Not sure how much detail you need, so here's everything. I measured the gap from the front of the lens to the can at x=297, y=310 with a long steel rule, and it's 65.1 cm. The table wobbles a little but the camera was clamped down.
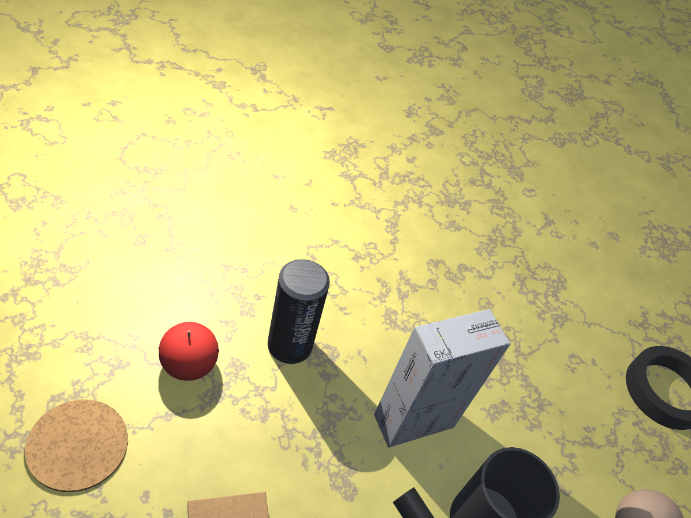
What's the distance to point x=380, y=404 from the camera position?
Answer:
approximately 68.7 cm
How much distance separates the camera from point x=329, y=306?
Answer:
approximately 78.8 cm
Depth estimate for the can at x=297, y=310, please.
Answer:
65.1 cm
